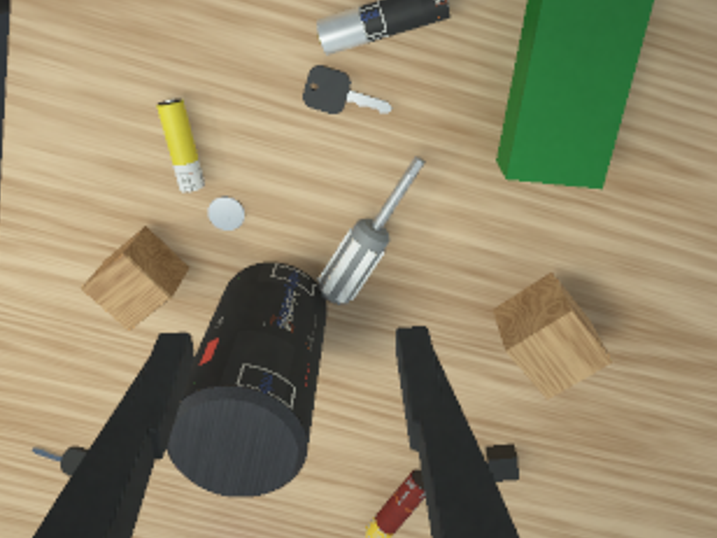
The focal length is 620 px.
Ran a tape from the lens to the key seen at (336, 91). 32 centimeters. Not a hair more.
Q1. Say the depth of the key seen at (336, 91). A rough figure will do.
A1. The depth is 32 centimeters.

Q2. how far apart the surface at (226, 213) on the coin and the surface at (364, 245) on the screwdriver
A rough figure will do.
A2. Straight line: 8 centimeters.

